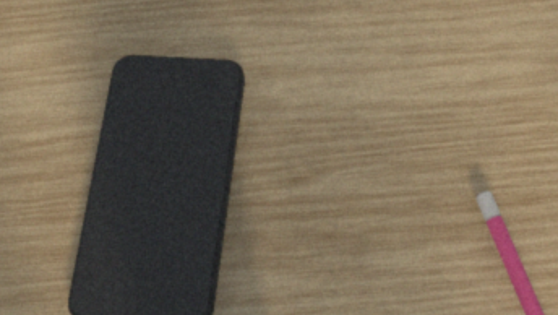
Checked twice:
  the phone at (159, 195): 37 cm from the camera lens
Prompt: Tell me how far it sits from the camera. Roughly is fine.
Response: That's given as 37 cm.

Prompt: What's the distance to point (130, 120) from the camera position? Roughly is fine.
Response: Depth: 38 cm.

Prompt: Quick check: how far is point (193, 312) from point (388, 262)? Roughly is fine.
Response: I get 8 cm.

